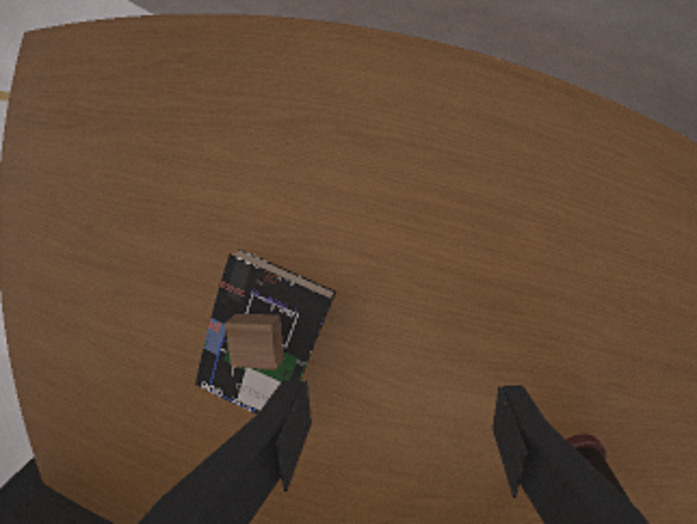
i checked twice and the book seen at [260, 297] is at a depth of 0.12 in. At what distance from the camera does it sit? 0.12 in can't be right. It looks like about 17.1 in.
